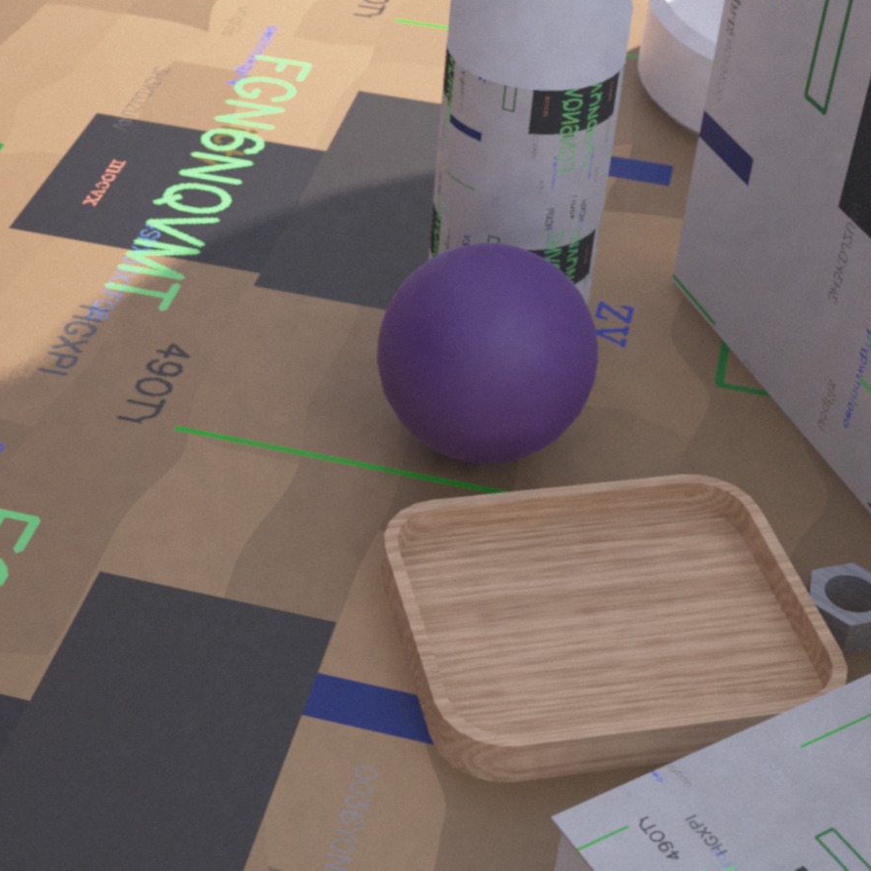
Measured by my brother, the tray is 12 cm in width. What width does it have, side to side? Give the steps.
Real size = 12.0 cm (your figure)
So the width is 12.0 cm.
